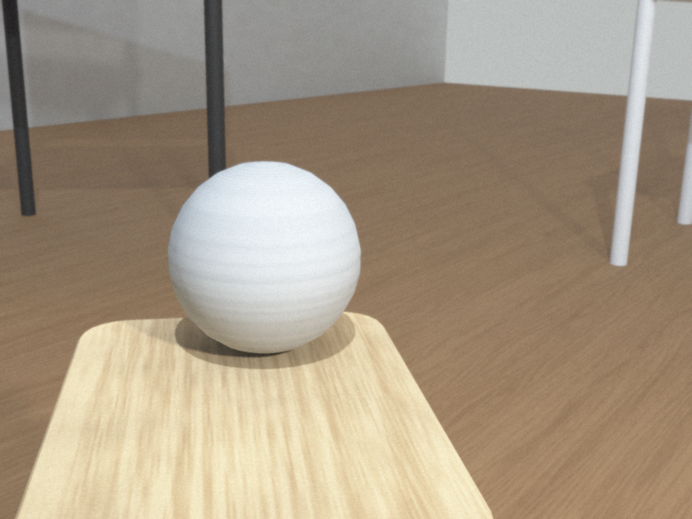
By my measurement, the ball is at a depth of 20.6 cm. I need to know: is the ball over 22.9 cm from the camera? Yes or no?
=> no
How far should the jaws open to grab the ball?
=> roughly 4.9 cm
